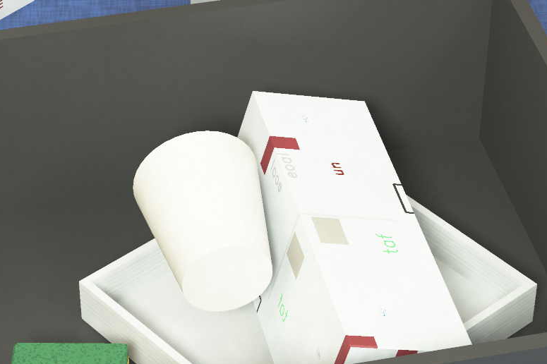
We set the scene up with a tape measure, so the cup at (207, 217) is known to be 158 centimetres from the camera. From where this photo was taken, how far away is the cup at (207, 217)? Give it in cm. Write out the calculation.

Depth = 158.0 cm (as stated)
Answer: 158.0 cm
